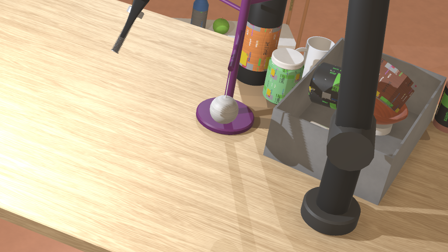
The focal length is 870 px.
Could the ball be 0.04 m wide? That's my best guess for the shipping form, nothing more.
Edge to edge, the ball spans 0.06 m.
